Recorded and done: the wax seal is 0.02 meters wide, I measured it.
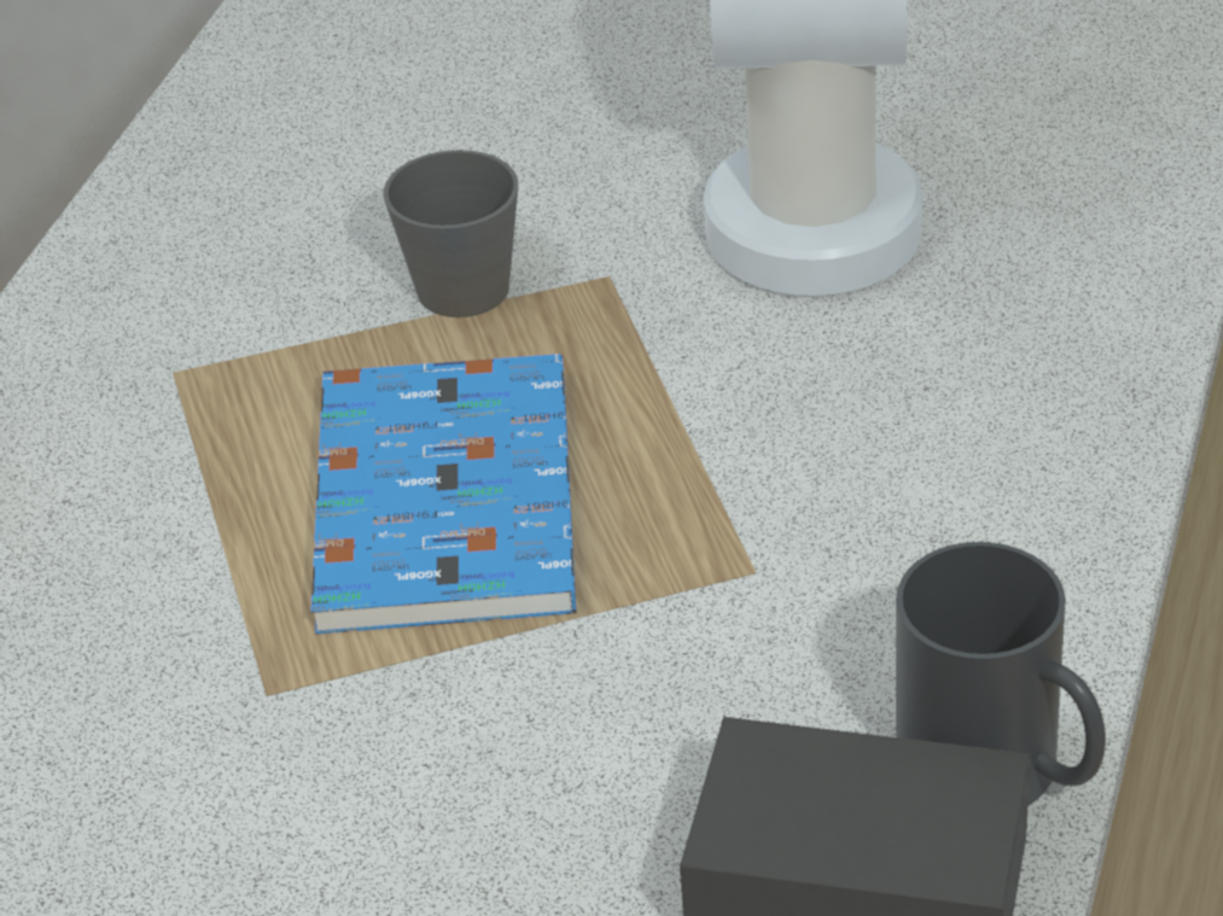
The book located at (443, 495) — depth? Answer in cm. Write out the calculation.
Actual span ≈ 13.9 cm
Opposite edges: (317, 502), (568, 484)
Apparent span = √((568 − 317)² + (502 − 484)²) = 252 px
Focal length ≈ 2850 px
Depth = focal length × actual span ÷ apparent span = 2850 × 13.9 ÷ 252 = 157.2 cm
